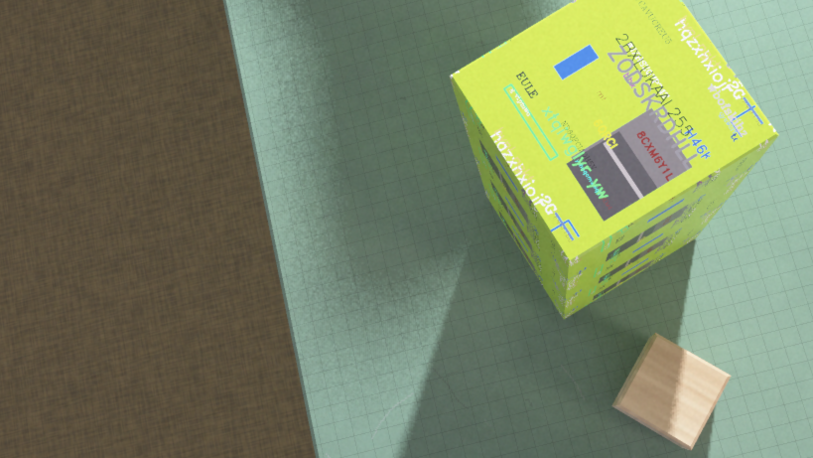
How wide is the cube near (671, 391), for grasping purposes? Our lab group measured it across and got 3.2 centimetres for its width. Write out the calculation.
Real size ~ 3.2 cm, as given
No estimate is needed, so the answer is 3.2 cm.
